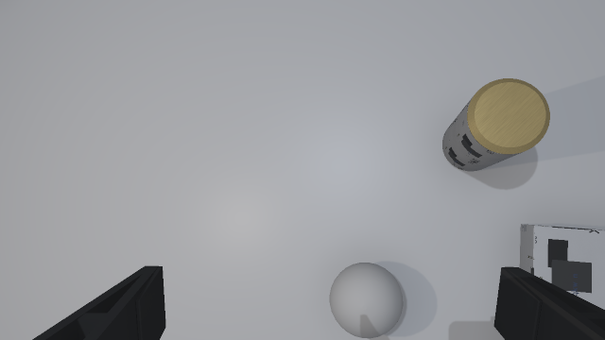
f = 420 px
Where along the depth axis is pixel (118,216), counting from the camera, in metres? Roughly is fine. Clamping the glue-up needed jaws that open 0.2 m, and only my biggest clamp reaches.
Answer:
0.48
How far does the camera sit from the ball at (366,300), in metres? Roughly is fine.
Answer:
0.36
